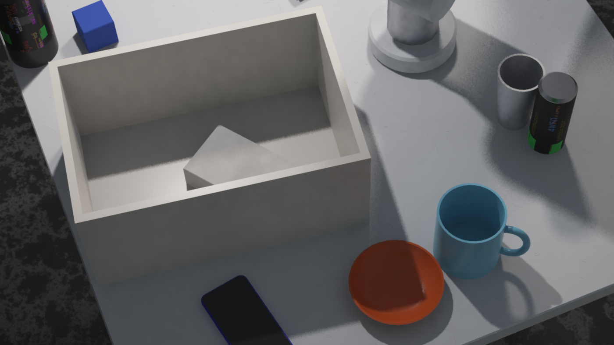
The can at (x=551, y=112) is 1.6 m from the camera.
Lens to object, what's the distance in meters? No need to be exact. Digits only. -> 1.6
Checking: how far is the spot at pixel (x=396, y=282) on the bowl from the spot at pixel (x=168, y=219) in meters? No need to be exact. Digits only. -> 0.3
